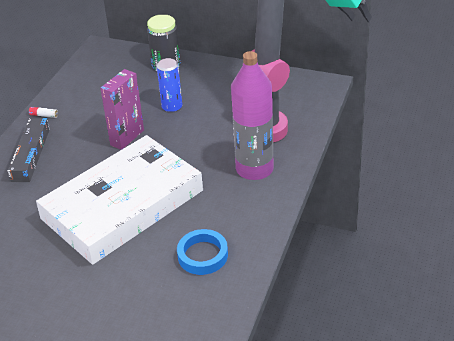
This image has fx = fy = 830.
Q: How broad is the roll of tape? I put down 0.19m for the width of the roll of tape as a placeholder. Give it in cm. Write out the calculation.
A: Distance ≈ 167.9 cm
Endpoints: (177, 252), (227, 252)
Size in pixels = 227 - 177 = 50 px
Actual size = distance × size in pixels / focal length = 167.9 × 50 / 830 = 10.1 cm
